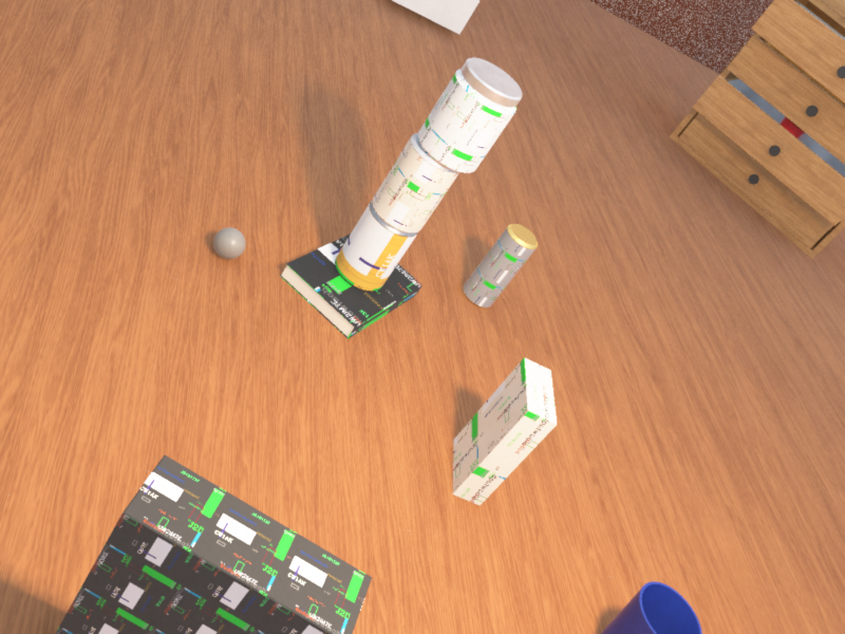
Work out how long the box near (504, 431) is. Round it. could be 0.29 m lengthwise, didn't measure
Around 0.18 m.
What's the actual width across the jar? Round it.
Around 0.08 m.
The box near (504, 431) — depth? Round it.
Around 0.99 m.
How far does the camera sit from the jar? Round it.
Around 1.02 m.
